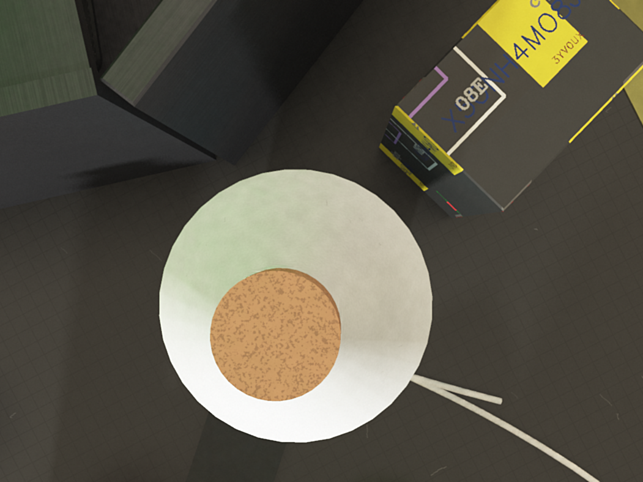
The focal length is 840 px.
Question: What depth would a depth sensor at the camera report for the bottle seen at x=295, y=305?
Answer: 19.3 cm

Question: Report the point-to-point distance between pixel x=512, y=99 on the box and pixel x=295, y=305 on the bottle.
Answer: 17.8 cm

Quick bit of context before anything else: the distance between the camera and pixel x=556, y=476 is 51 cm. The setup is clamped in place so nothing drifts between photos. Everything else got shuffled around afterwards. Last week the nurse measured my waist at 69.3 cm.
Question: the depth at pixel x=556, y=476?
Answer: 51 cm

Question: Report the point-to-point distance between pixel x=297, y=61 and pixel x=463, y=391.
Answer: 21.9 cm

